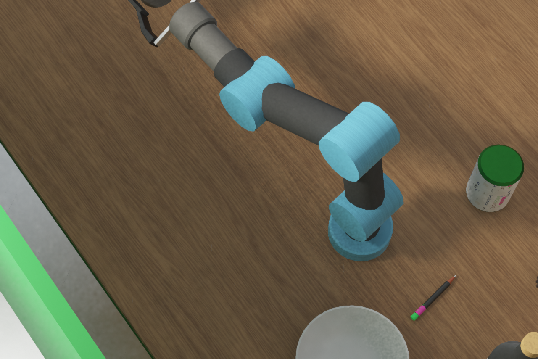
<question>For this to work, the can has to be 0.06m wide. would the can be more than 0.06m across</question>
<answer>yes</answer>
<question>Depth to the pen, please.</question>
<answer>1.79m</answer>
